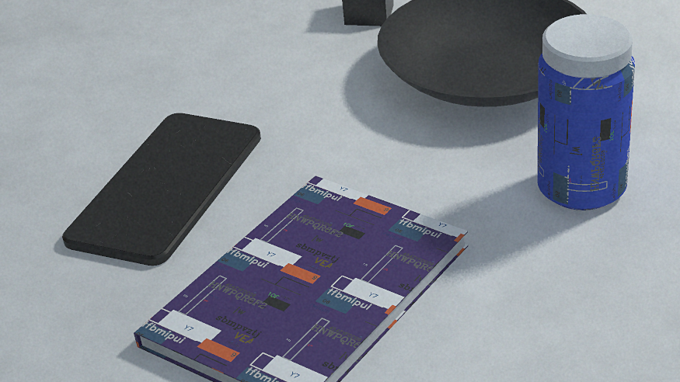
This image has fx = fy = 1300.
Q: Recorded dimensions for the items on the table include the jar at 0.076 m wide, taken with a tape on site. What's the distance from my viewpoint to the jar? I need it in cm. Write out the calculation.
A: Actual size ≈ 7.6 cm (your figure)
Opposite edges: (537, 110), (631, 113)
Size in pixels = √((631 − 537)² + (113 − 110)²) = 94 px
Depth = focal length × actual size ÷ size in pixels = 1300 × 7.6 ÷ 94 = 105.1 cm
